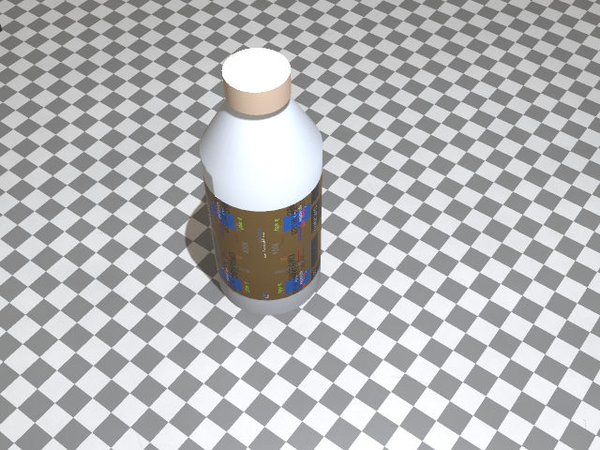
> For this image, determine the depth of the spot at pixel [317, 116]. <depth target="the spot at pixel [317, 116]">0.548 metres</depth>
0.548 metres.
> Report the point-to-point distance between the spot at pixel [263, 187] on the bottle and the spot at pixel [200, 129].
0.19 metres.
